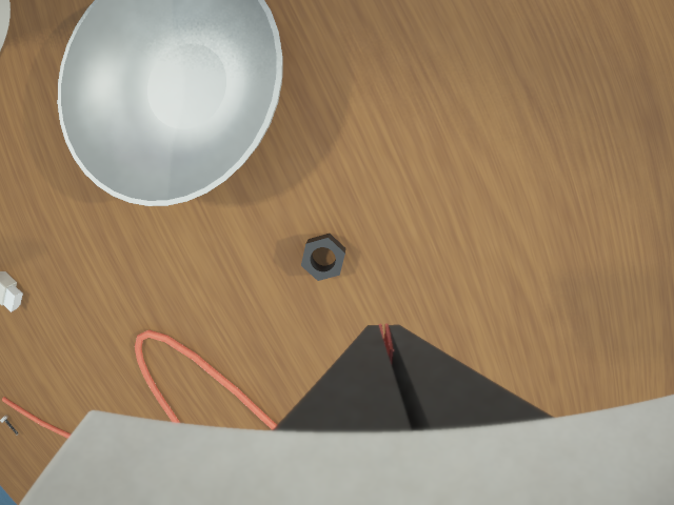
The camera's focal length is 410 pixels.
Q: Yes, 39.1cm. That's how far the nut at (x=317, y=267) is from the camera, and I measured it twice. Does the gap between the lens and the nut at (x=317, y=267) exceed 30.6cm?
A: yes
